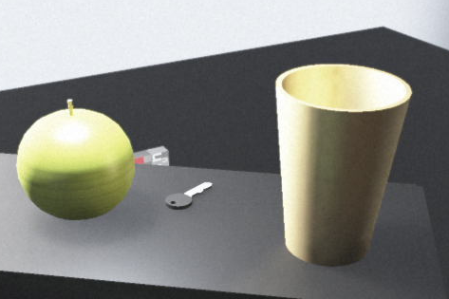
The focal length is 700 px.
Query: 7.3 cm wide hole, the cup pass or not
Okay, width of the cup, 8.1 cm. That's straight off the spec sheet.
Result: Nope
